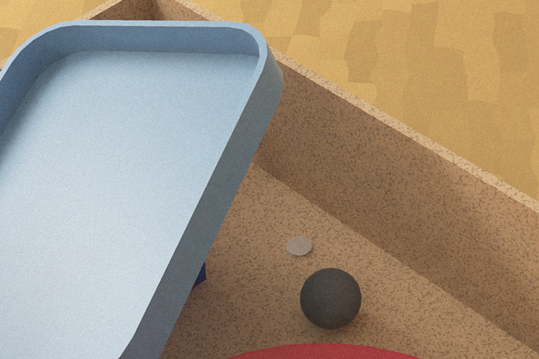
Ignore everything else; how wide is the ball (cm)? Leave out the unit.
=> 3.9
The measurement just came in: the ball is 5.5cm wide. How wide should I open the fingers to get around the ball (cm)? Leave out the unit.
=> 5.5
